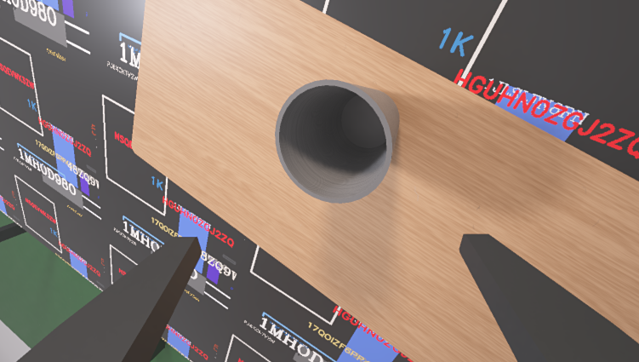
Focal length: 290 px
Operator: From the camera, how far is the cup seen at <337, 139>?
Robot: 24 cm
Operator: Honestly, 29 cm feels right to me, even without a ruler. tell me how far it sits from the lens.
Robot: 24 cm
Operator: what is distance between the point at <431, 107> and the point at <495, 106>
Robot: 4 cm
